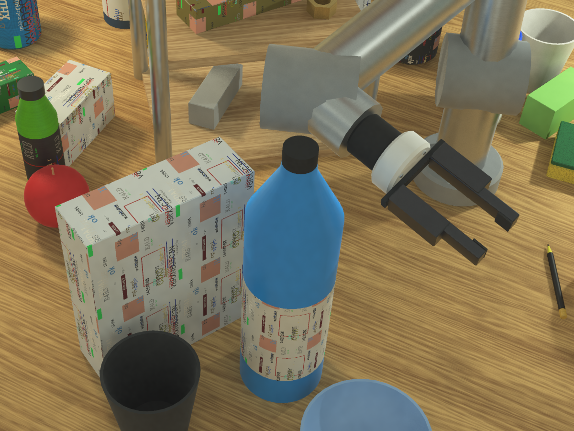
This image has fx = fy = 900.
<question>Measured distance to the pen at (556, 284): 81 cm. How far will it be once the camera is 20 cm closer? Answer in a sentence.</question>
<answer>That comes to 61 cm.</answer>
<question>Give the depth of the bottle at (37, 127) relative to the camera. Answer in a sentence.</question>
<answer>The camera is 80 cm from the bottle at (37, 127).</answer>
